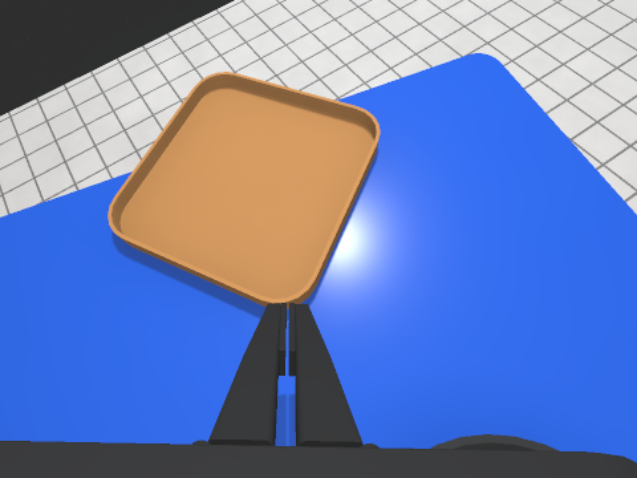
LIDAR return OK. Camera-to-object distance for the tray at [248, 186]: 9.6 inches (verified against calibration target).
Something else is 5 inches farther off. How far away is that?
14.6 inches.

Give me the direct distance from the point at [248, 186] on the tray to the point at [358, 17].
Approximately 7.1 inches.

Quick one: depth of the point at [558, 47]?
Approximately 11.5 inches.

